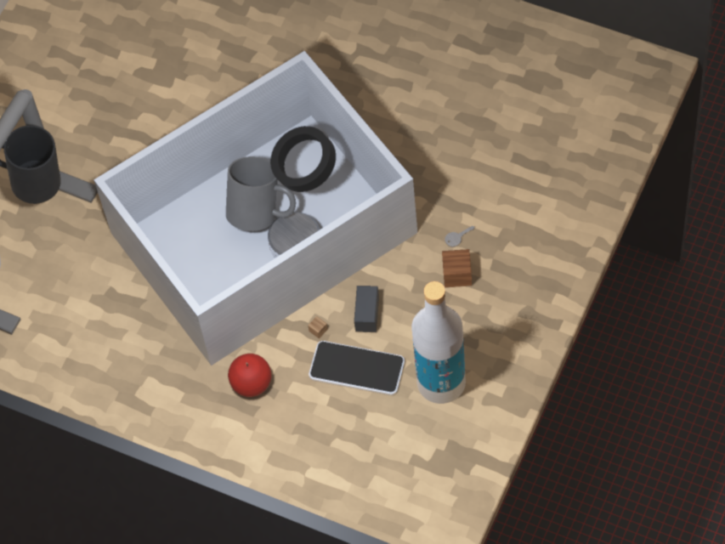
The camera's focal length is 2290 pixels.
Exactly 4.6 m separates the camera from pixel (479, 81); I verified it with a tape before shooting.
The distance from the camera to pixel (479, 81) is 4.6 m.
